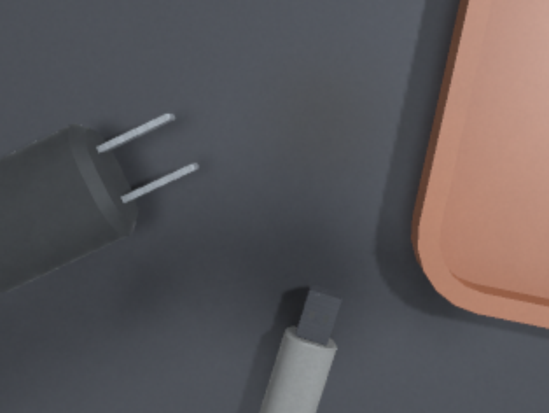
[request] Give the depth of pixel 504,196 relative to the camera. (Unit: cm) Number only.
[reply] 18.3
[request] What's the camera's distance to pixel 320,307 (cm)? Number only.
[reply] 18.2
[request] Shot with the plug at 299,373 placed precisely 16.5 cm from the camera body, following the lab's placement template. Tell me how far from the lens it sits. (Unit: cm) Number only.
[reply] 16.5
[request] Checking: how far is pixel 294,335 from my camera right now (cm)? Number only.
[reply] 16.8
